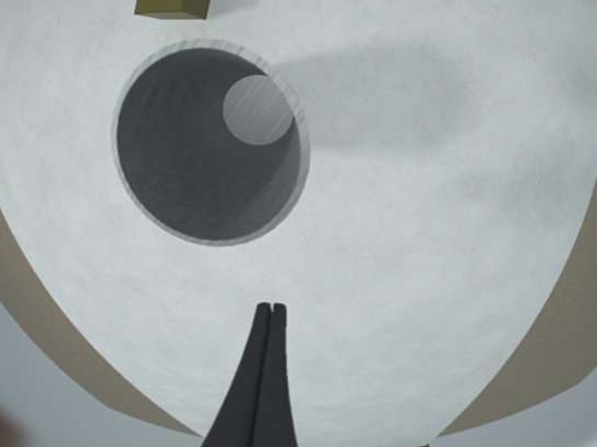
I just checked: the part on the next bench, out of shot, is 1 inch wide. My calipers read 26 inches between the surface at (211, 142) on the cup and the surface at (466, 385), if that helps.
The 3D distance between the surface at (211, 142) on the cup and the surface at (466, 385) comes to 26 inches.
